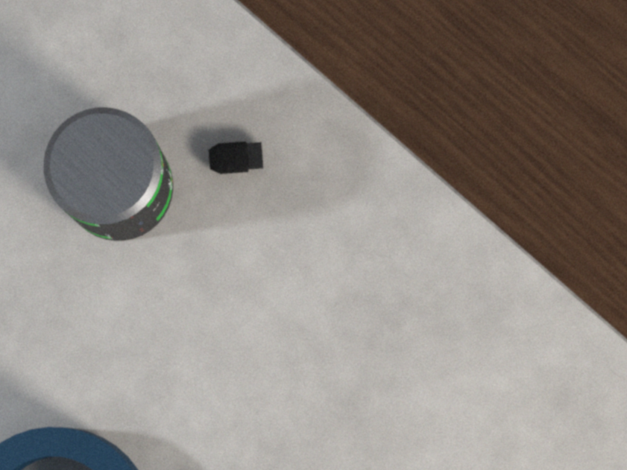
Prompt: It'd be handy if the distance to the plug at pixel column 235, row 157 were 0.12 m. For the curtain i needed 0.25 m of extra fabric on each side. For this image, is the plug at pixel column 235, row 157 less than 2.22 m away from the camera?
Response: yep

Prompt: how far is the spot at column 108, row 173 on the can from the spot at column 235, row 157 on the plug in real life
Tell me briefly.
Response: Straight line: 0.13 m.

